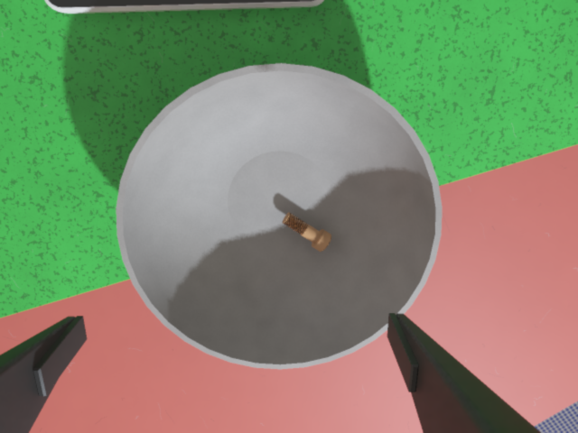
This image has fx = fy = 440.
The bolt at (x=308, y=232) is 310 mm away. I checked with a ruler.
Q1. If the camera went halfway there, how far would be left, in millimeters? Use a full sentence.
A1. That would be 155 millimeters.

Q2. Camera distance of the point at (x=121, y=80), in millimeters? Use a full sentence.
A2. Seen from the camera, the point at (x=121, y=80) lies at a depth of 291 millimeters.

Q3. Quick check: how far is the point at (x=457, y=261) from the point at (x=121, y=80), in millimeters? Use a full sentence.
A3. Going straight from the point at (x=457, y=261) to the point at (x=121, y=80) covers 276 millimeters.

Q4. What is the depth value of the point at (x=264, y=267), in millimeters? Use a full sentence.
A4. The depth of the point at (x=264, y=267) is 330 millimeters.

